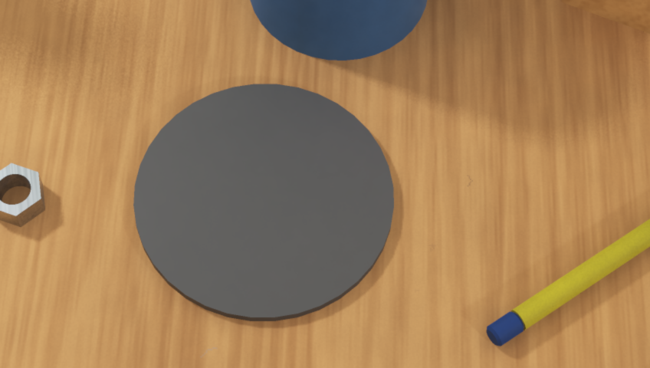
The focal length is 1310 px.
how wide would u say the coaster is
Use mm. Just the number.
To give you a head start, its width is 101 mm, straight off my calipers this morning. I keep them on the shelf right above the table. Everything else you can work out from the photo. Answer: 101
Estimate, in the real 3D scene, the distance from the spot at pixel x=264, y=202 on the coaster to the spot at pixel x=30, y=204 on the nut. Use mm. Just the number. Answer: 89
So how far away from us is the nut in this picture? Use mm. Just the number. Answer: 498
